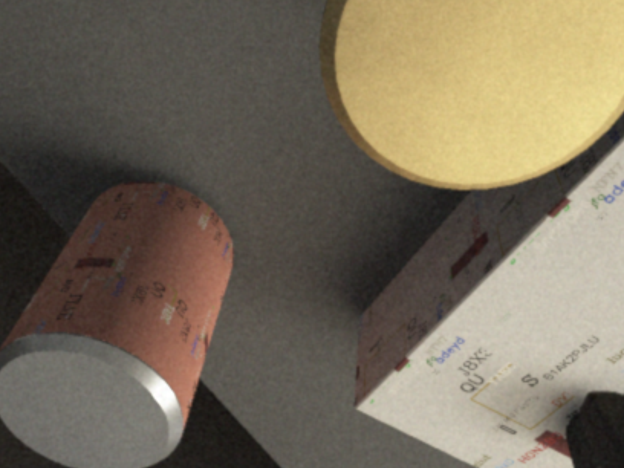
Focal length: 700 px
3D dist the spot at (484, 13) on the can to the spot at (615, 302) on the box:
5.7 in.
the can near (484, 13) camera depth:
6.1 in.
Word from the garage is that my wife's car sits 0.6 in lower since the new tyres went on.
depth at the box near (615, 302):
10.2 in.
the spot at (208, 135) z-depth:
11.9 in.
